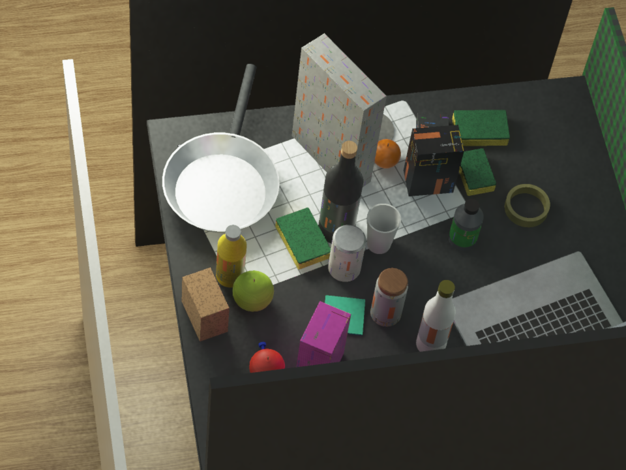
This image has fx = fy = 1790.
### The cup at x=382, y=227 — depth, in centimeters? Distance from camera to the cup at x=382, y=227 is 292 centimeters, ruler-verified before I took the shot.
292 centimeters

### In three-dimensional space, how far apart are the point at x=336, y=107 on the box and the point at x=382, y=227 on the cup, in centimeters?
Roughly 22 centimeters

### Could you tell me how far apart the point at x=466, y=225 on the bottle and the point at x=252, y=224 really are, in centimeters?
Roughly 34 centimeters

